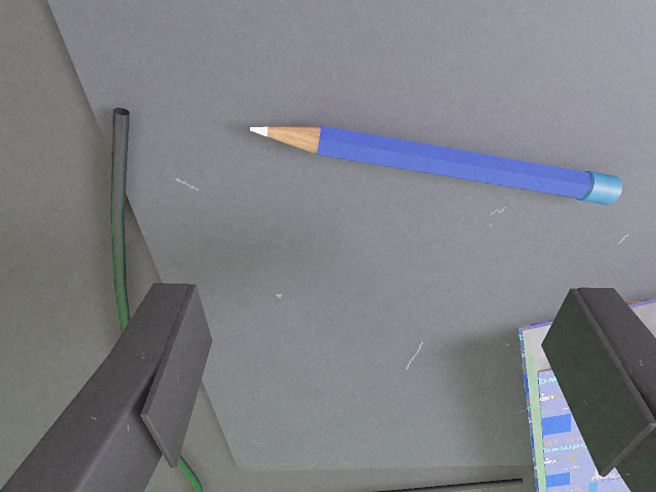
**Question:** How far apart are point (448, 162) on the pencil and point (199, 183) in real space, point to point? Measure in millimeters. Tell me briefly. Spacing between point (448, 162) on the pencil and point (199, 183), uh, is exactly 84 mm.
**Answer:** According to the information above, 84 mm.

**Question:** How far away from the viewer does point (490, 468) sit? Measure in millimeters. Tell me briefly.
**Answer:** 300 mm from the camera.

